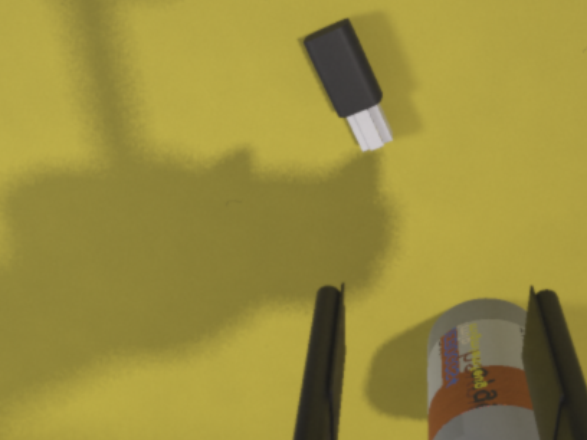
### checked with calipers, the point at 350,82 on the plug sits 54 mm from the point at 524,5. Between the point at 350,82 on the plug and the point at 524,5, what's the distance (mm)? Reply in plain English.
Going straight from the point at 350,82 on the plug to the point at 524,5 covers 54 mm.

